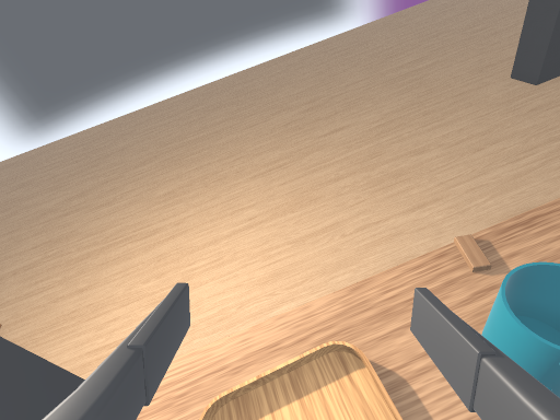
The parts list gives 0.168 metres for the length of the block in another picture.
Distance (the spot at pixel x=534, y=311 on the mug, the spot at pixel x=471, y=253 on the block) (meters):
0.096
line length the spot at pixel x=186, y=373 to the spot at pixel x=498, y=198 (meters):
1.633
